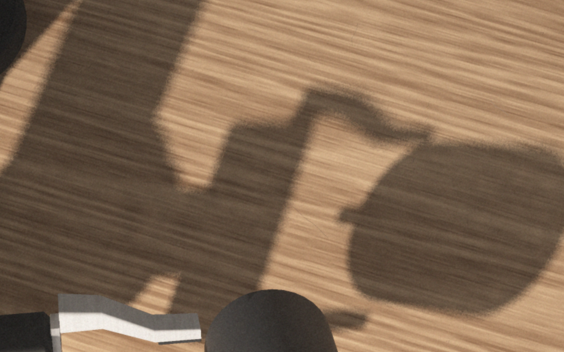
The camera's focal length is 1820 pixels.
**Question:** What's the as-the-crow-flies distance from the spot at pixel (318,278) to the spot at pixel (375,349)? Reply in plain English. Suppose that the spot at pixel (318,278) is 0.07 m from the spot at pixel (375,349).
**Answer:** Straight line: 0.07 m.

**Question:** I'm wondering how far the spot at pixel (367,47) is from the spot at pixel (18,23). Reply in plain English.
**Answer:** Straight line: 0.28 m.

